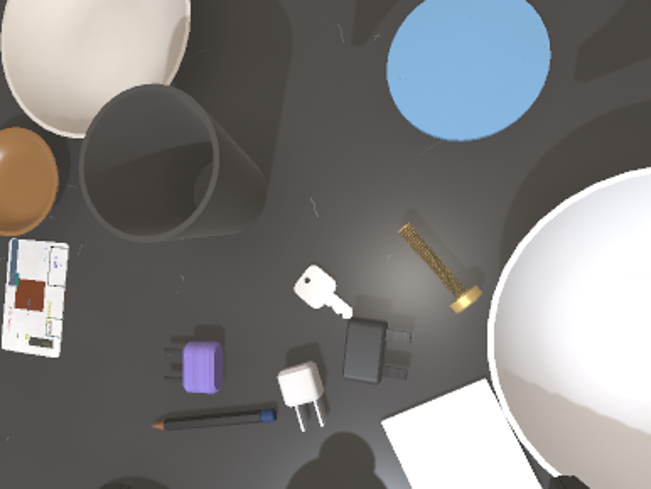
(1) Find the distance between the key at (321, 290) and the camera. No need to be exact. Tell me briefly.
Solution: 33 cm from the camera.
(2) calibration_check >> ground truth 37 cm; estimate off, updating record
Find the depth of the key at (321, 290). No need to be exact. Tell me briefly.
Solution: 37 cm from the camera.
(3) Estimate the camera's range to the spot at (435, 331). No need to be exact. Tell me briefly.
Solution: The depth is 35 cm.
